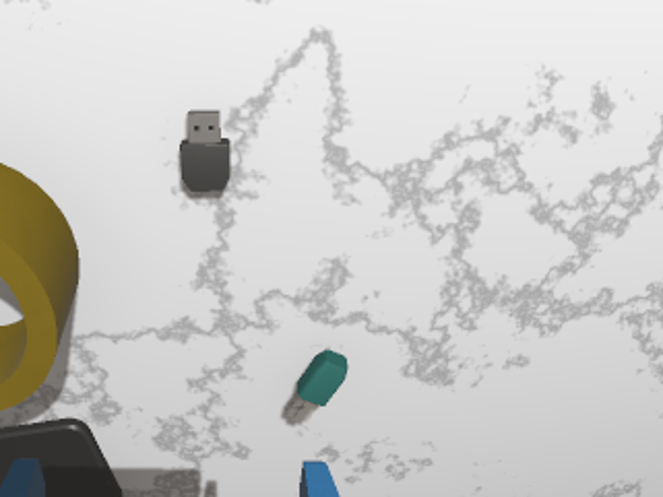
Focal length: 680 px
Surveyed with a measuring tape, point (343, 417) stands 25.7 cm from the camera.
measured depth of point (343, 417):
25.7 cm
